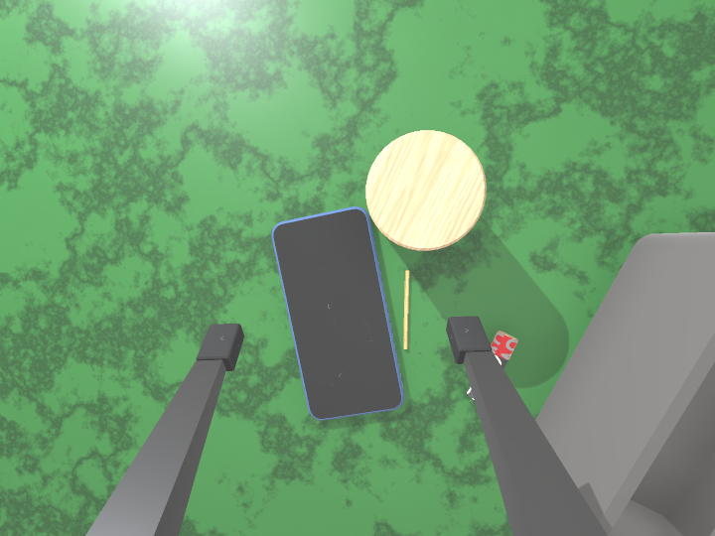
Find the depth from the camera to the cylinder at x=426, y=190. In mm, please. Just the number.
178
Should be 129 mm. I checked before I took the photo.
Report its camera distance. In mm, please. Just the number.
129
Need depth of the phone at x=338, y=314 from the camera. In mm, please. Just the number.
184
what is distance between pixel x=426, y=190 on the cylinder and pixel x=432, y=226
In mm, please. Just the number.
13
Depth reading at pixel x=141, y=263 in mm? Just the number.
198
